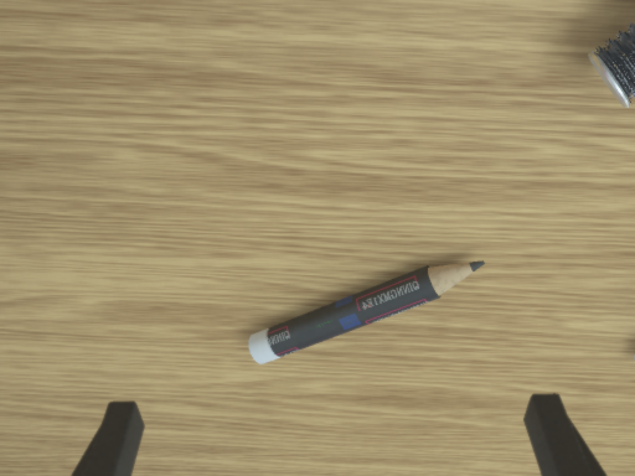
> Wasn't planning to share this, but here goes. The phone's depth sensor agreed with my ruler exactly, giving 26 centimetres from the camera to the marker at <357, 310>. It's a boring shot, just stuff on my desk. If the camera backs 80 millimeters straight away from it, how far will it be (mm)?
340 millimeters
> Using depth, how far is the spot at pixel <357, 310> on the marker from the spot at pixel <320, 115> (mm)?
~93 millimeters
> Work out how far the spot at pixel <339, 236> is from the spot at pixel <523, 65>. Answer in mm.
~99 millimeters
